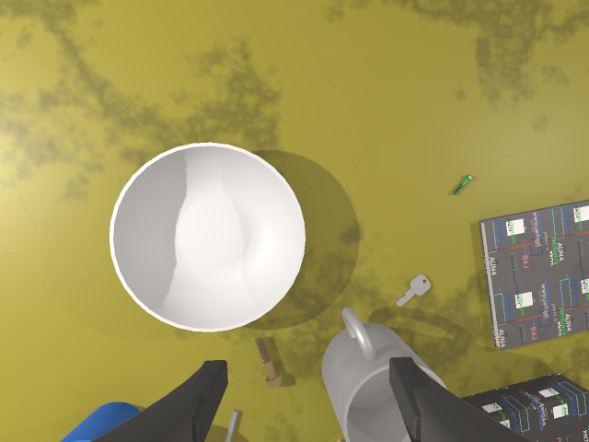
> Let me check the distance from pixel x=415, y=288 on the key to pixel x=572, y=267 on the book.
17.5 cm
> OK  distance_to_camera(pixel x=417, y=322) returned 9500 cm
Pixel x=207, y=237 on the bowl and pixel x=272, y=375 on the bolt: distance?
14.8 cm
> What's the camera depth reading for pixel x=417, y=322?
It looks closer to 42.9 cm, so I'd double-check that 9500 cm.
